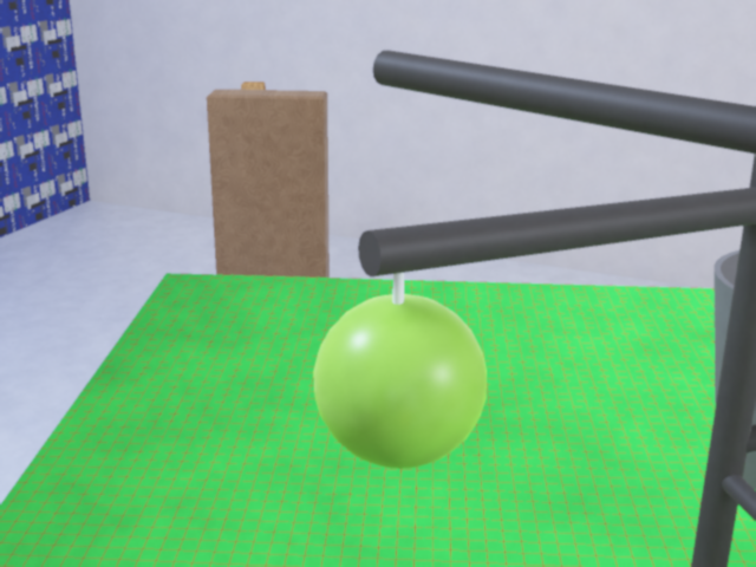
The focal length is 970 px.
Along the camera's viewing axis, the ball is 220 millimetres out.
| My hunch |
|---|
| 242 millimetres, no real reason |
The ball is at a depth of 220 millimetres.
